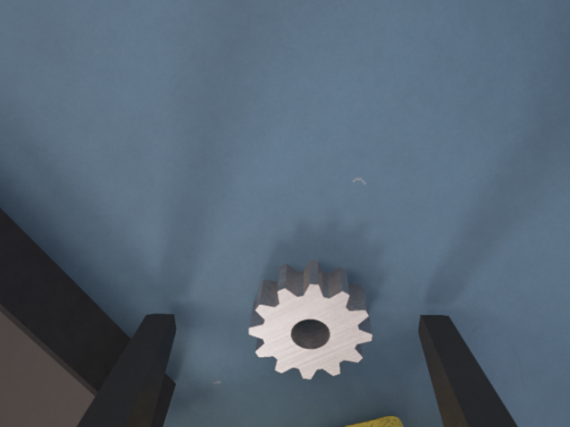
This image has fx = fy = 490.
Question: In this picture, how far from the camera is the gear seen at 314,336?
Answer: Approximately 13.2 cm.

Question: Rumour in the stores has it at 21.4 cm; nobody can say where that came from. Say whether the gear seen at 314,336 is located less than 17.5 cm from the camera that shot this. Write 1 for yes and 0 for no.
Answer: 1

